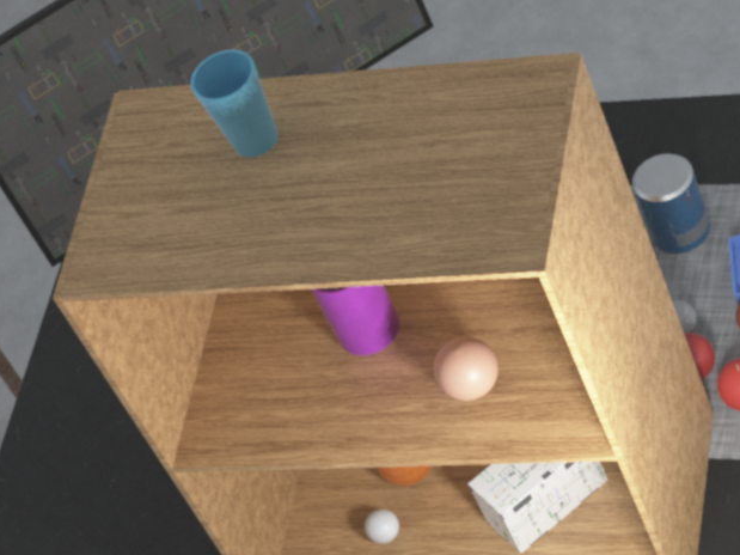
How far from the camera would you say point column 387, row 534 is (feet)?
9.9 ft.
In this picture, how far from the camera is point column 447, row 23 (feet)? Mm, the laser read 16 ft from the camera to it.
16 ft.
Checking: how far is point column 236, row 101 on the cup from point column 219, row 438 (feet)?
1.4 ft.
